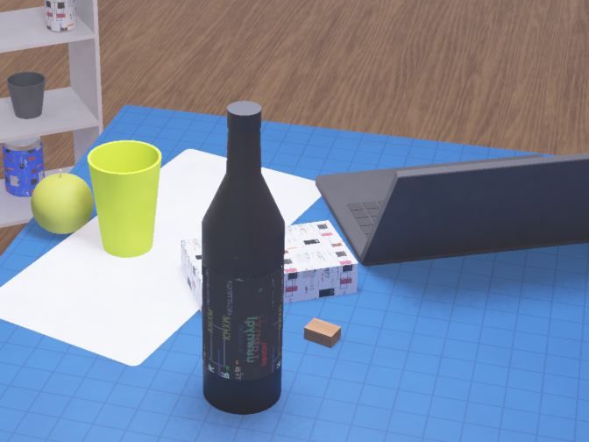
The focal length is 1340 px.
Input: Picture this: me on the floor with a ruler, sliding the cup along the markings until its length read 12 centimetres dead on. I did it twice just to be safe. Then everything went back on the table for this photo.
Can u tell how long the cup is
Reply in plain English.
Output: 12 centimetres.
